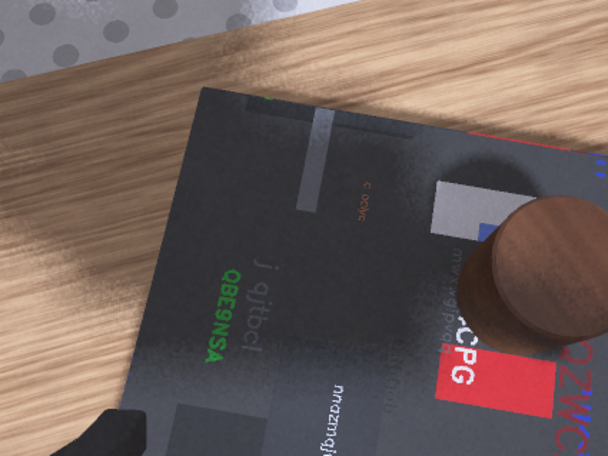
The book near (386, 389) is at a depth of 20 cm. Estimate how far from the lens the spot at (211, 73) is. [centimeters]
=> 27.7
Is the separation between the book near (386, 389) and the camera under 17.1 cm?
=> no
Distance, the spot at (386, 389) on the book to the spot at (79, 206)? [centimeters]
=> 14.5
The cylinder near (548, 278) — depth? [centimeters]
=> 16.2
